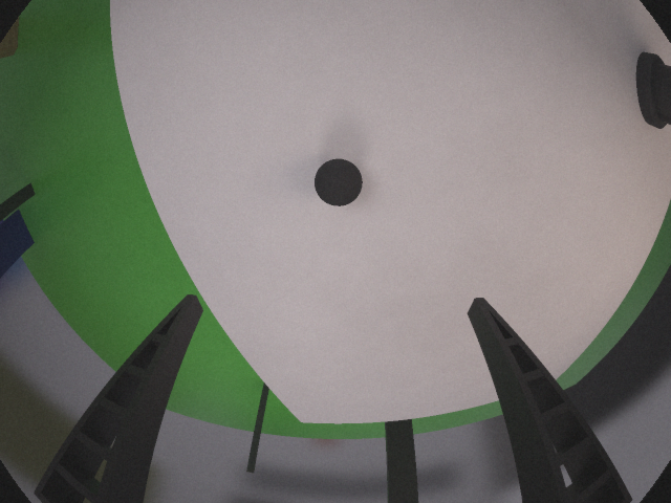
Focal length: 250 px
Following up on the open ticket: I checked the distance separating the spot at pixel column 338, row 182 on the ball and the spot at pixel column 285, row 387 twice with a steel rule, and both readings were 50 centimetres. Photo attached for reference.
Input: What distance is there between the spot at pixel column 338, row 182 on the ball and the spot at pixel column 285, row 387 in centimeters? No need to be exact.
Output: 50 centimetres
